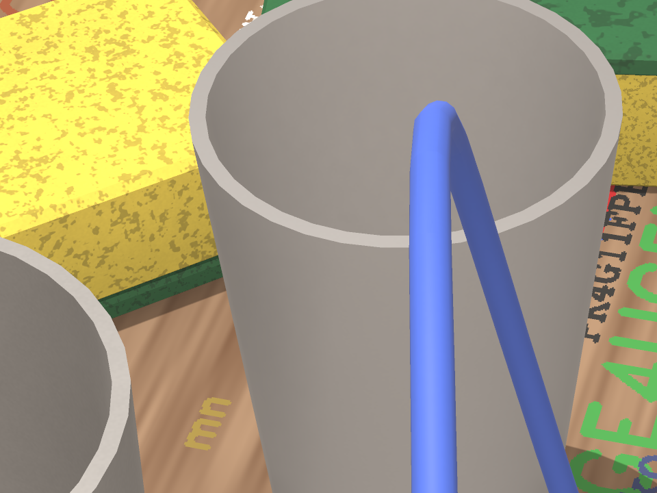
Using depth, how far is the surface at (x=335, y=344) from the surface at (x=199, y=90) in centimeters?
They're about 5.3 centimeters apart.
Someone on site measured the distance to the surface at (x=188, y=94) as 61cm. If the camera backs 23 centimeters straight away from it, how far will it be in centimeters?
It works out to 84 centimeters.
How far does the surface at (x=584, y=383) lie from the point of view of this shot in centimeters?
That's 58.7 centimeters.
